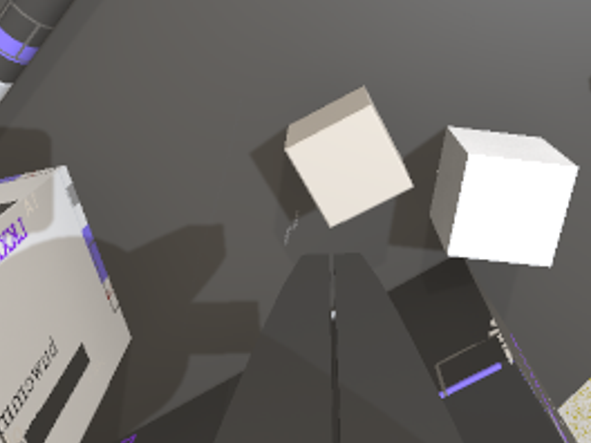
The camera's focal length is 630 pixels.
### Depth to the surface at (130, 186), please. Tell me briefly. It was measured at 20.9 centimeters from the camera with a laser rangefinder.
The depth is 20.9 centimeters.

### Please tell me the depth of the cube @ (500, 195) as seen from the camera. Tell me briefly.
The camera is 17.3 centimeters from the cube @ (500, 195).

